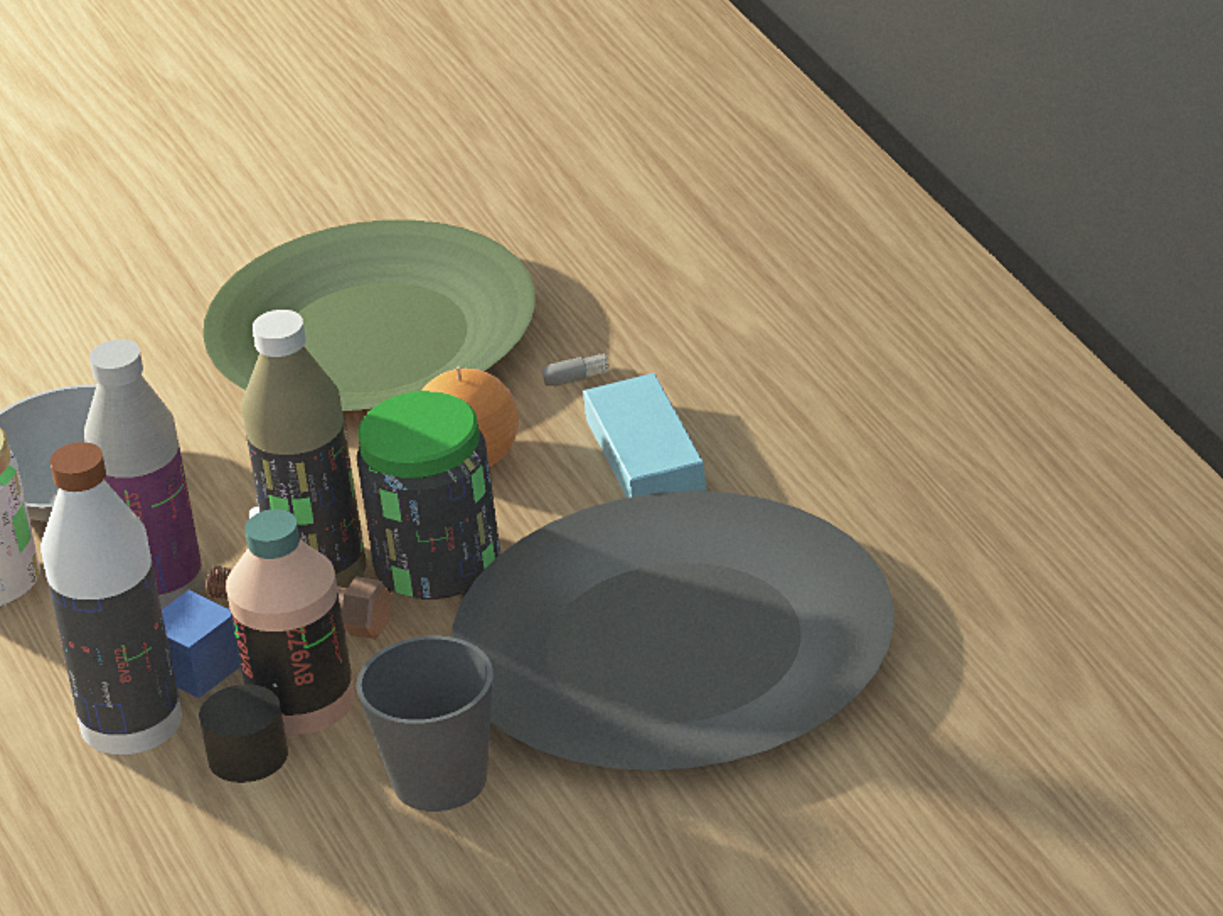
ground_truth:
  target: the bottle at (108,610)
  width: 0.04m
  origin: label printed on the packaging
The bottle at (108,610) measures 0.04m across.
